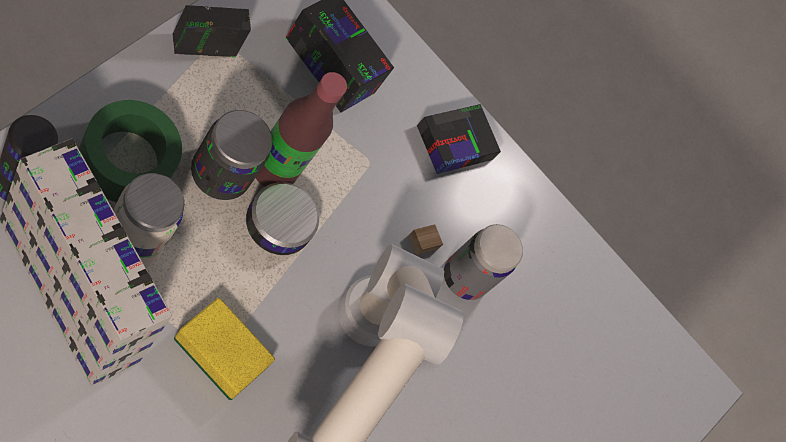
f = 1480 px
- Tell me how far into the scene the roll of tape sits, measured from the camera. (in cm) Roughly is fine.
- about 177 centimetres
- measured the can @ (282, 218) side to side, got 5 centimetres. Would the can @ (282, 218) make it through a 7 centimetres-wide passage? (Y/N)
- Y
